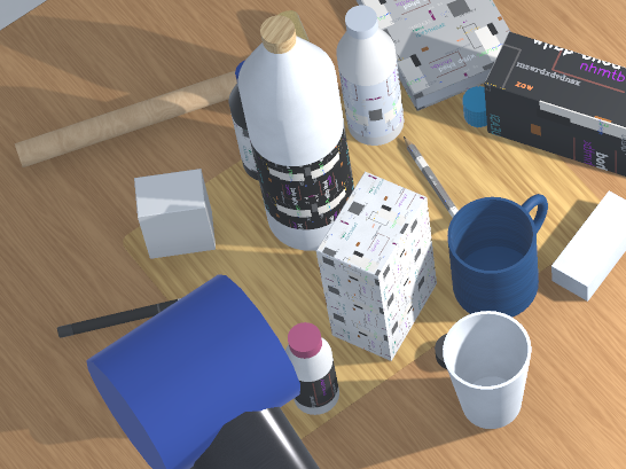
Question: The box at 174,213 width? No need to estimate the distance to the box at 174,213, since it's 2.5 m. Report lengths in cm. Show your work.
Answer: Distance = 250.0 cm (as stated)
Edges: (138, 219), (210, 208)
Span in pixels = sqrt((210 - 138)**2 + (219 - 208)**2) = 73 px
Focal length ~ 2650 px
True span = distance * span in pixels / focal length = 250.0 * 73 / 2650 = 6.9 cm
